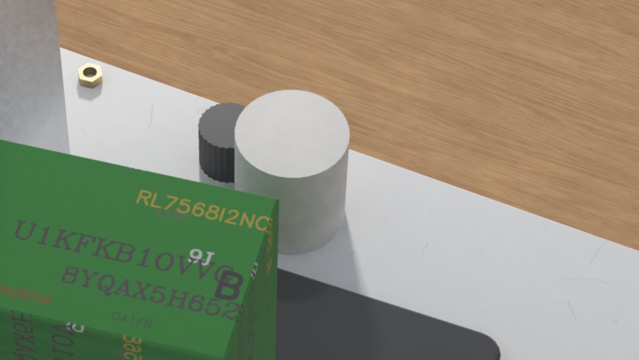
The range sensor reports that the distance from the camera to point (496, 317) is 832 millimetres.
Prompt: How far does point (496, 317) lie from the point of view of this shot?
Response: From what you told me, 832 millimetres.

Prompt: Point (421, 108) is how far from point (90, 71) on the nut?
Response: I get 996 millimetres.

